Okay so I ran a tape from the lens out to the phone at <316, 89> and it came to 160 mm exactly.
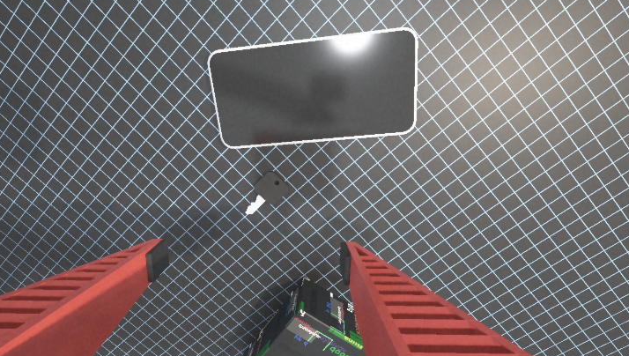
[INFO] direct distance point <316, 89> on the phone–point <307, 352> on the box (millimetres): 154
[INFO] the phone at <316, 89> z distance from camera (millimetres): 160
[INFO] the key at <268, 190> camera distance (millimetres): 181
